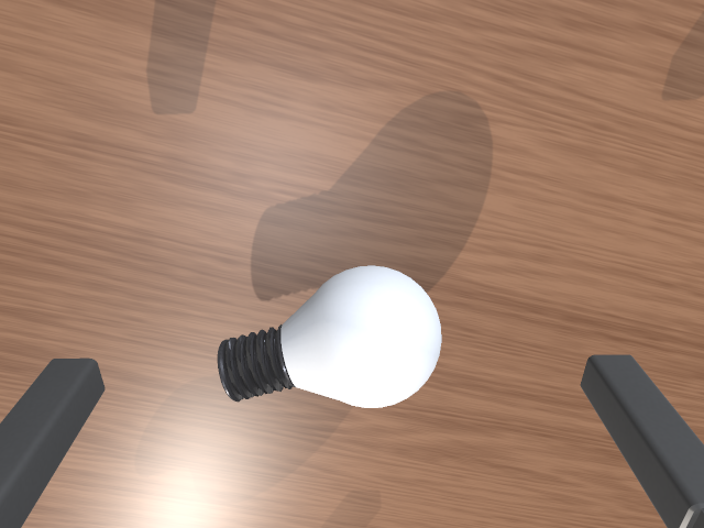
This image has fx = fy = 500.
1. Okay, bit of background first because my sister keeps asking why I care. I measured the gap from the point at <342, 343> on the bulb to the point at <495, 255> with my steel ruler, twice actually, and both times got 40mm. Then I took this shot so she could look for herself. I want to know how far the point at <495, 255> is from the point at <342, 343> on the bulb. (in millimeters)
40
